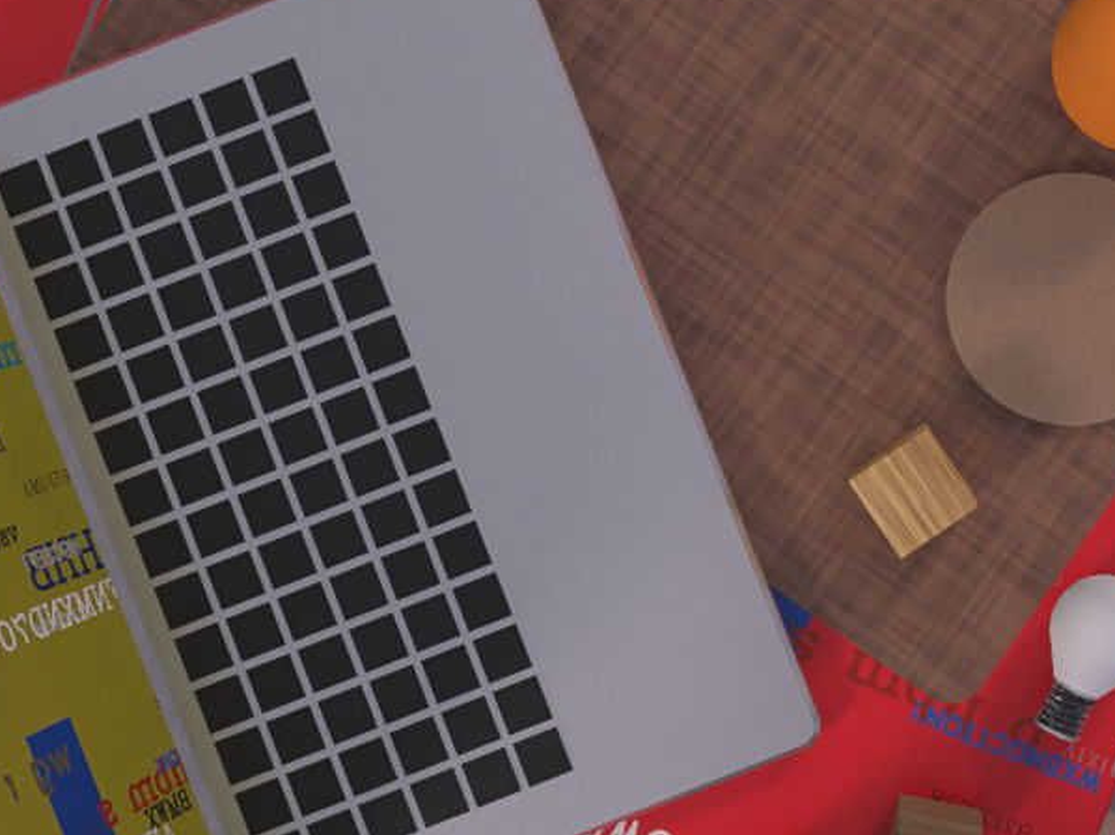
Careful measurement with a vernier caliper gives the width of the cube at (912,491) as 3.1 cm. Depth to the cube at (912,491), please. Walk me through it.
Real size = 3.1 cm (from the question)
Edge pixels: (874, 517), (951, 464)
Apparent size = √((951 − 874)² + (517 − 464)²) = 93 px
Focal length ≈ 2490 px
Depth = focal length × real size ÷ apparent size = 2490 × 3.1 ÷ 93 = 83.0 cm
